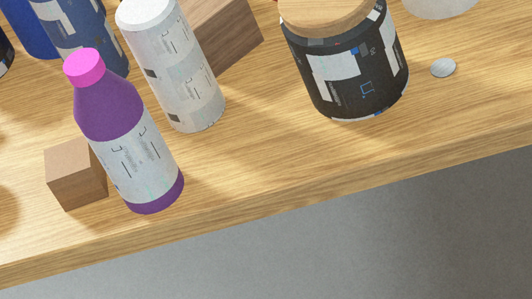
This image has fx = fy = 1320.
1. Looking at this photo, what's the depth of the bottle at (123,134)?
103.4cm
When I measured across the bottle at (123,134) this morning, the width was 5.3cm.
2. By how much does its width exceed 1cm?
4.3cm
